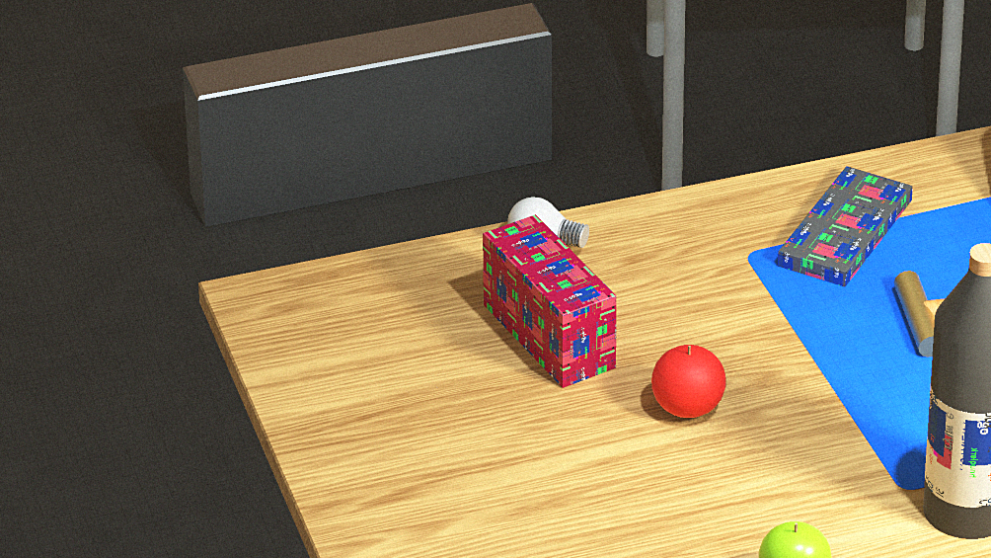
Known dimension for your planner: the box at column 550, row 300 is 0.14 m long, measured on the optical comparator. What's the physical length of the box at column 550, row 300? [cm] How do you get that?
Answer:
Actual span = 14.0 cm (as stated)
So the length is 14.0 cm.
